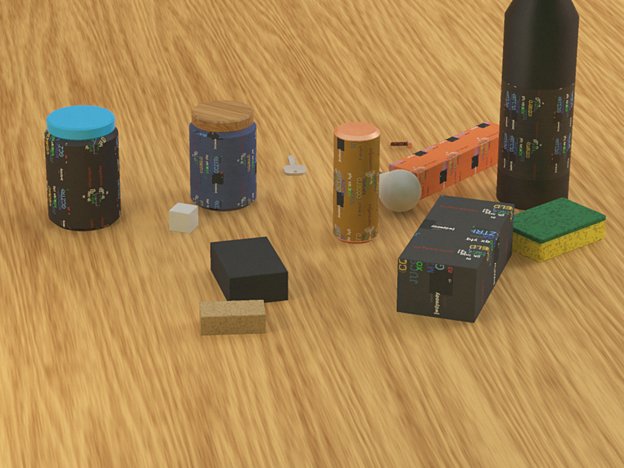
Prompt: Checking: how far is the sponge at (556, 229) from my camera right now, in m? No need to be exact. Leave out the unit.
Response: 2.3

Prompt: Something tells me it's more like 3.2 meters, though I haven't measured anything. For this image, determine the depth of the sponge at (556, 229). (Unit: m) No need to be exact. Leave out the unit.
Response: 2.3

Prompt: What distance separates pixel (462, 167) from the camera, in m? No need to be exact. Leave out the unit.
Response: 2.5

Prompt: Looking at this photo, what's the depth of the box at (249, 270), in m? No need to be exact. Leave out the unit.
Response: 2.2

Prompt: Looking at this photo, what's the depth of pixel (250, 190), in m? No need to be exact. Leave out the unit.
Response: 2.5

